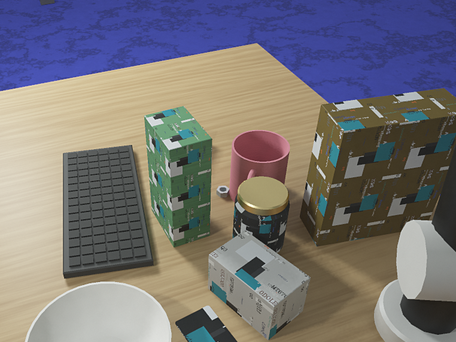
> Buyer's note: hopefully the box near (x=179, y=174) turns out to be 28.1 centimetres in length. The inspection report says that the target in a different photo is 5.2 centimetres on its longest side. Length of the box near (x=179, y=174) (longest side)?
20.2 centimetres
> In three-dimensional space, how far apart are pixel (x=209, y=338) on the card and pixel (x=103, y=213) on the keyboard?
27.9 centimetres
